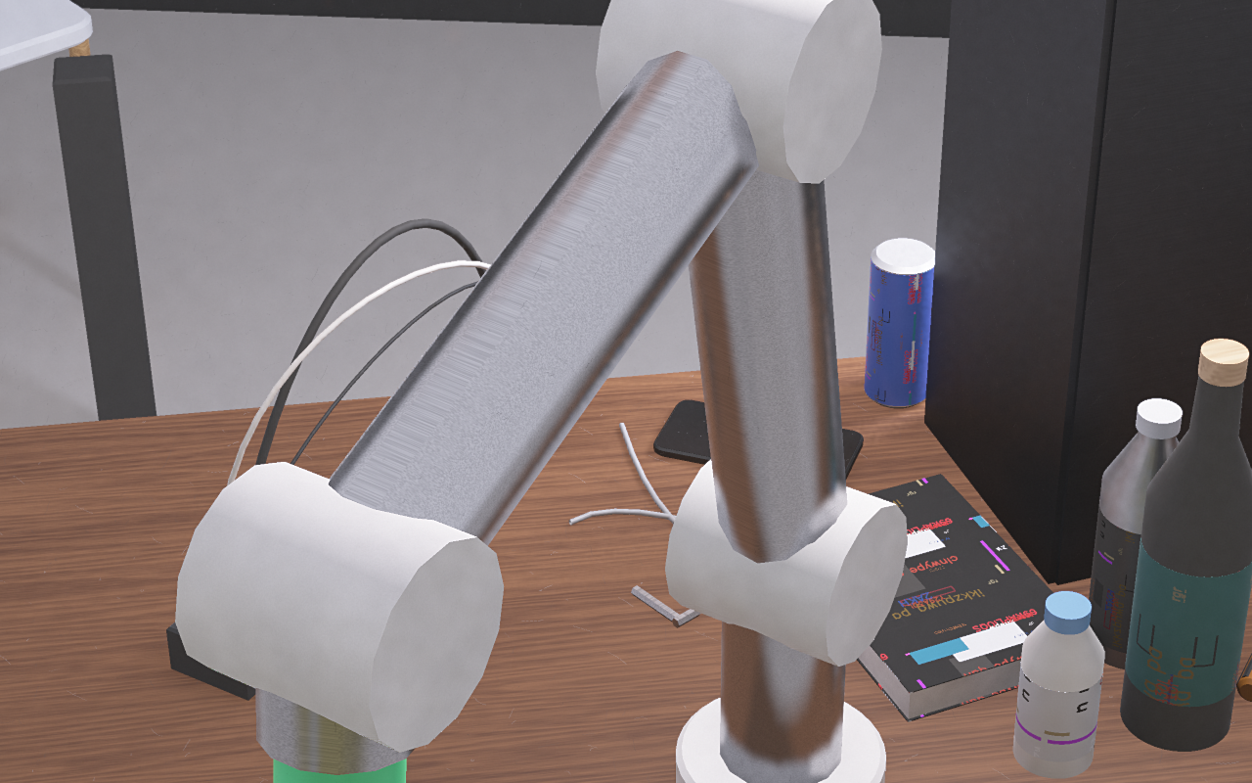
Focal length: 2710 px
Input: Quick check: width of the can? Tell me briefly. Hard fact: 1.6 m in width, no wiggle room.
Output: Roughly 0.05 m. The 1.6 m figure must have the wrong number or unit.
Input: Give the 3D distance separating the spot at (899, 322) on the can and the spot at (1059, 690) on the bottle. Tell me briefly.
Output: Around 0.45 m.
